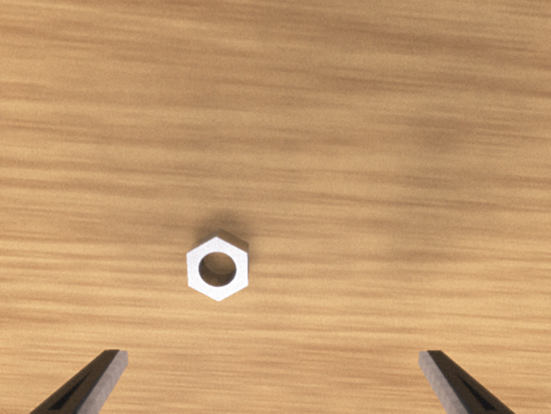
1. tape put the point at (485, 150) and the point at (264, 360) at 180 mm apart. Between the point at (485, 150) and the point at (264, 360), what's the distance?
It comes to 180 mm.
